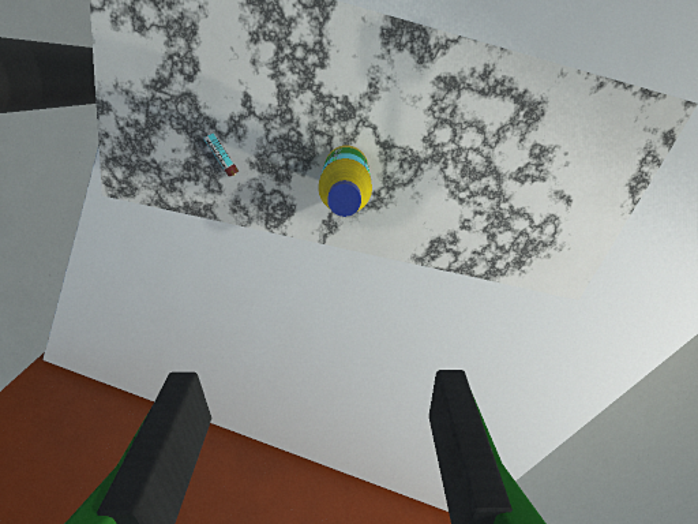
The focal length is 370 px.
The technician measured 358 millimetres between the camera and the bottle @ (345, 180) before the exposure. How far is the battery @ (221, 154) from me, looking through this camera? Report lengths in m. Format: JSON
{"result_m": 0.461}
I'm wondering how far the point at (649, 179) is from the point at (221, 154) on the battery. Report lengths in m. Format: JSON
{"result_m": 0.554}
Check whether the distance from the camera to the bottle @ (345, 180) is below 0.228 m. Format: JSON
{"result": false}
